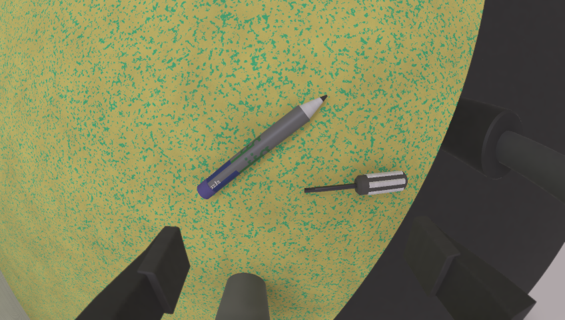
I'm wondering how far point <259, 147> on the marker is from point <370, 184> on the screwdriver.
Roughly 10.6 cm.
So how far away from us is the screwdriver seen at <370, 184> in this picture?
It's about 21.9 cm away.
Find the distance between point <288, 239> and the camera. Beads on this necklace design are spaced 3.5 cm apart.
It's about 26.2 cm away.
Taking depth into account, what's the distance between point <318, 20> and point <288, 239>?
Estimated: 22 cm.
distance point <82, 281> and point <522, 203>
That's roughly 253.1 cm.
